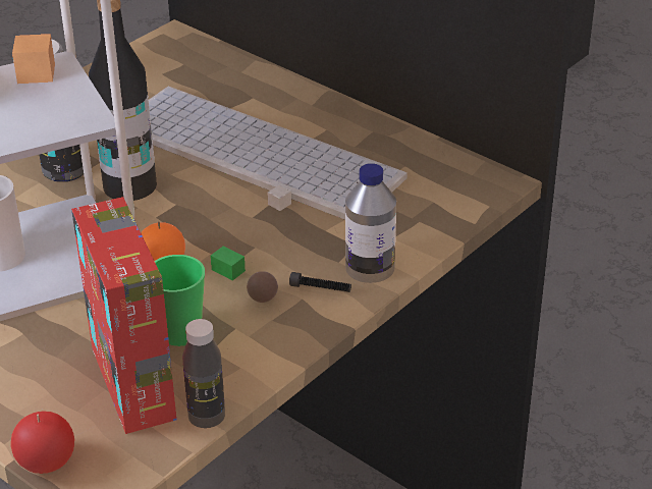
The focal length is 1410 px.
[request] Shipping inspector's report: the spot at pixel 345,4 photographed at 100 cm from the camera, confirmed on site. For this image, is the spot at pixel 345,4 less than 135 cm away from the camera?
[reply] yes
